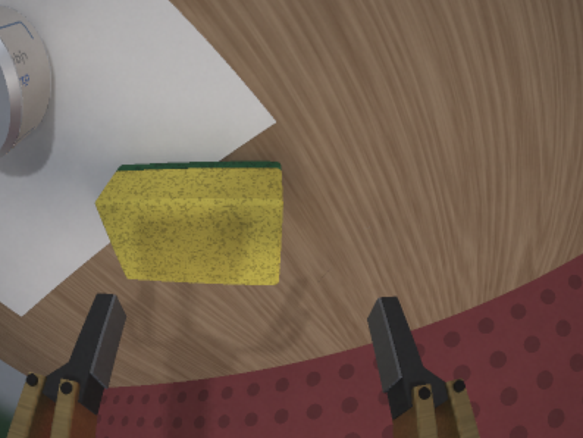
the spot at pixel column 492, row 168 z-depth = 175 mm
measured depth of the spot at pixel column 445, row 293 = 255 mm
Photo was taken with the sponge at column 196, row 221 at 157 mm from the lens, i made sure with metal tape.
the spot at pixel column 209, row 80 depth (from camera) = 149 mm
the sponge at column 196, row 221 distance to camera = 157 mm
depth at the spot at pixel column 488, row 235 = 232 mm
